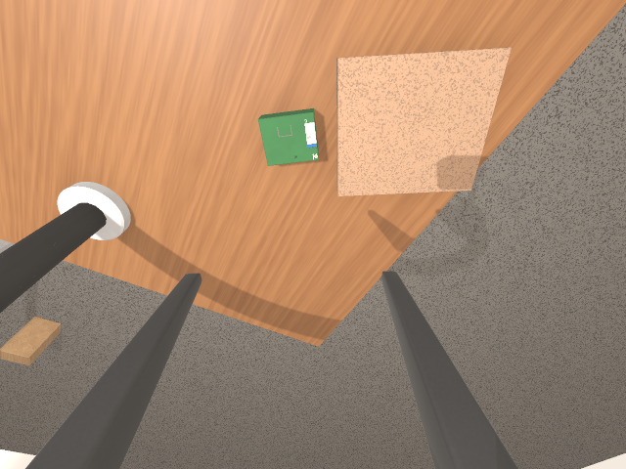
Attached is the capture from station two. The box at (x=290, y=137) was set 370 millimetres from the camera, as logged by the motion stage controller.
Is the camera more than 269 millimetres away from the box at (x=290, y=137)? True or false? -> true
